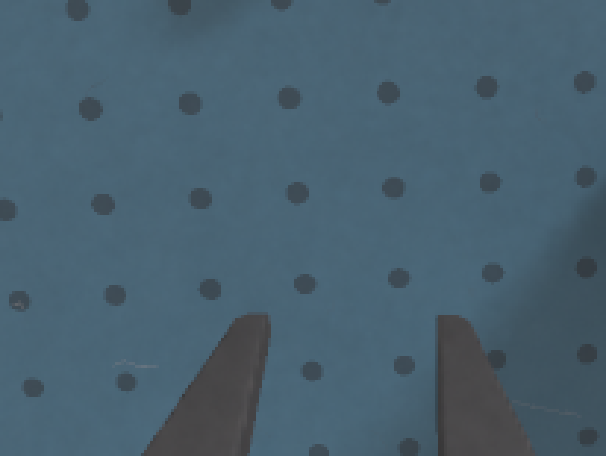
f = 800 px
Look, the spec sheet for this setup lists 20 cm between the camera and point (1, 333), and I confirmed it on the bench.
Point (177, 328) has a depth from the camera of 20 cm.
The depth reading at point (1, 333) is 20 cm.
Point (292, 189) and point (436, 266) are 4 cm apart.
